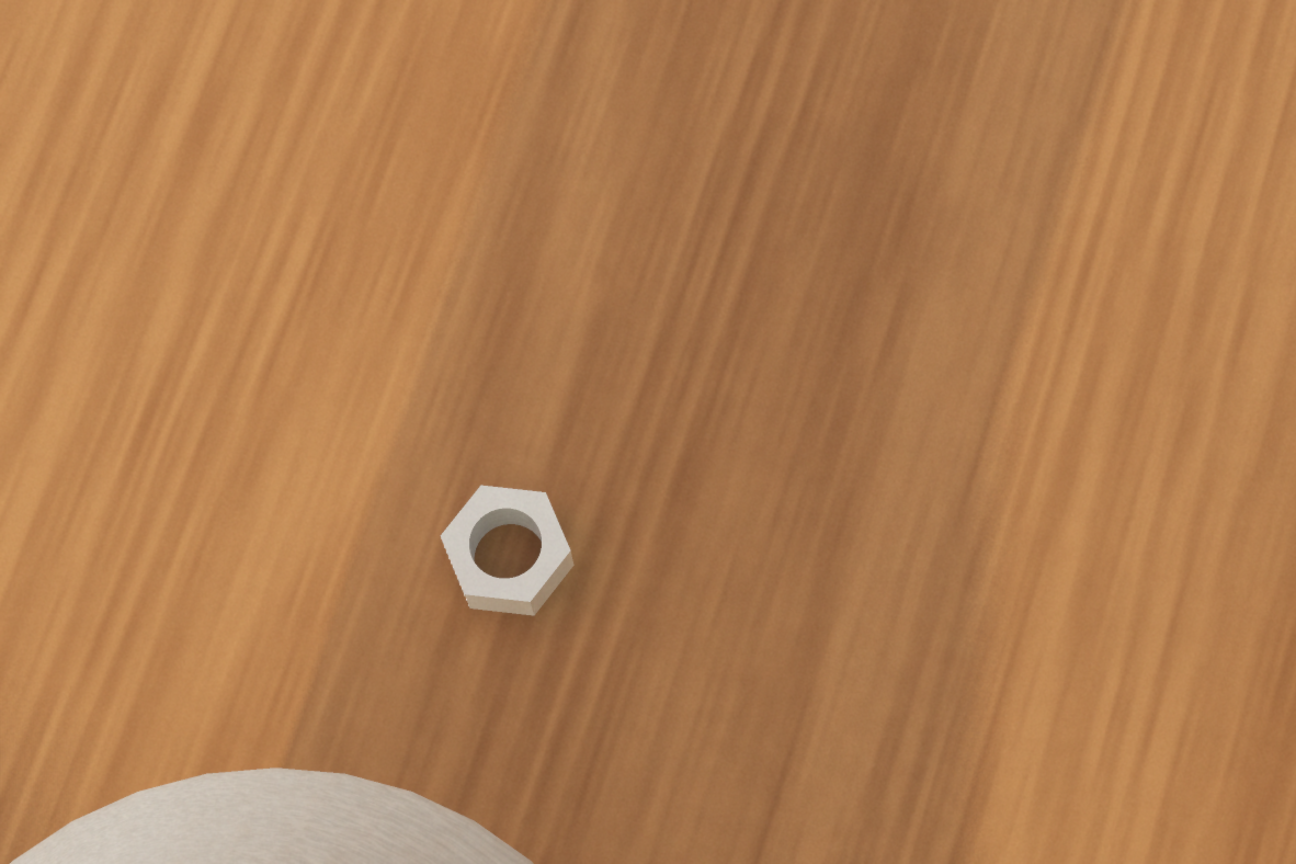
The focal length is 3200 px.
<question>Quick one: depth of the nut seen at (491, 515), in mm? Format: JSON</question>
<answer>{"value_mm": 362}</answer>
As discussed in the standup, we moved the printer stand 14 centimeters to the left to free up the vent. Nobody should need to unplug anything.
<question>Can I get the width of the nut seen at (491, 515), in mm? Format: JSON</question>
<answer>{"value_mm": 13}</answer>
